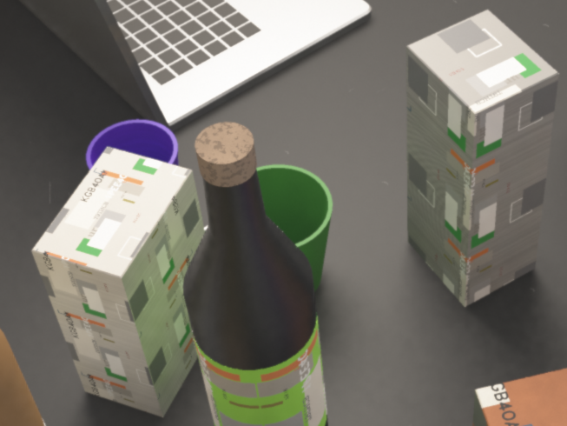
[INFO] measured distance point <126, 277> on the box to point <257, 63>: 0.389 m.
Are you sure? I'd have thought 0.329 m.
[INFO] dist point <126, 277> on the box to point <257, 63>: 0.389 m.
